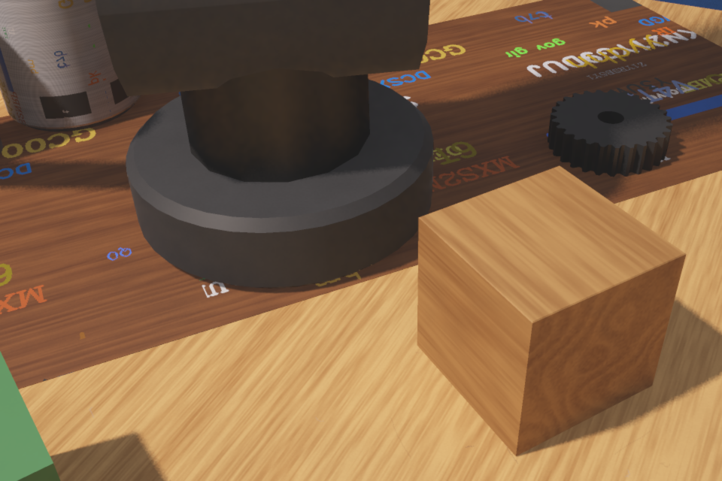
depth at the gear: 0.397m.
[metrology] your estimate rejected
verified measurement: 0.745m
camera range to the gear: 0.745m.
